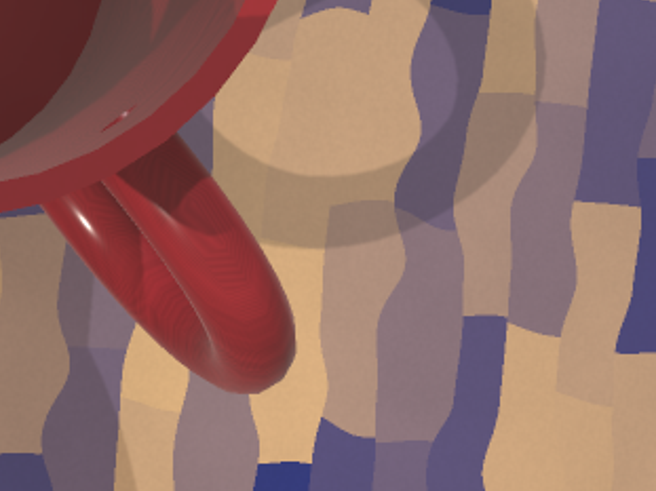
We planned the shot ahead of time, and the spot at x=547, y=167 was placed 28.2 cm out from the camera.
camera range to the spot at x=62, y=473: 25.7 cm
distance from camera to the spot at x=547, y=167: 28.2 cm
